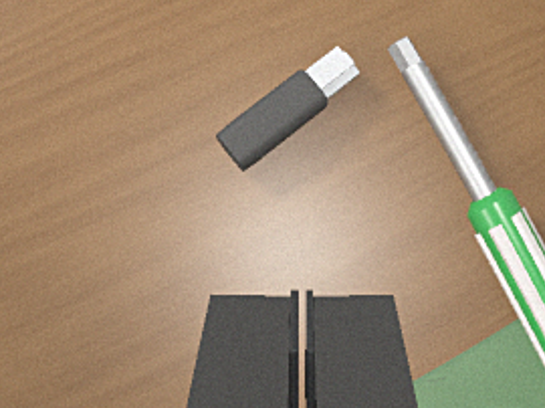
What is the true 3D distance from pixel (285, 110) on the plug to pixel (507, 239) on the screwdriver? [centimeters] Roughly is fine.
About 8 centimeters.
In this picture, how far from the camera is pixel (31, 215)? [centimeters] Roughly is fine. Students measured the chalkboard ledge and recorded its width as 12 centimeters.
About 22 centimeters.
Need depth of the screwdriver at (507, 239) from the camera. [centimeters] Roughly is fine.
About 21 centimeters.
